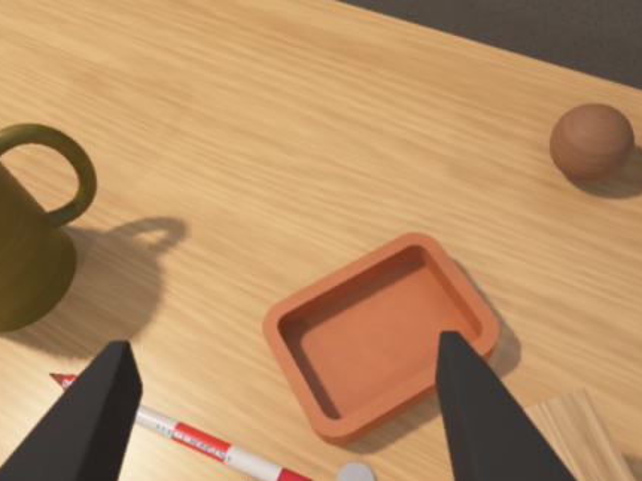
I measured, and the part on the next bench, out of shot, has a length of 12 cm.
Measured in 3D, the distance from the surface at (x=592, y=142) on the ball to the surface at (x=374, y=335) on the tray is 15 cm.
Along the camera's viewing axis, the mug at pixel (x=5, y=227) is 30.1 cm out.
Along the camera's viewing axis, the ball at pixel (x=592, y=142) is 32.3 cm out.
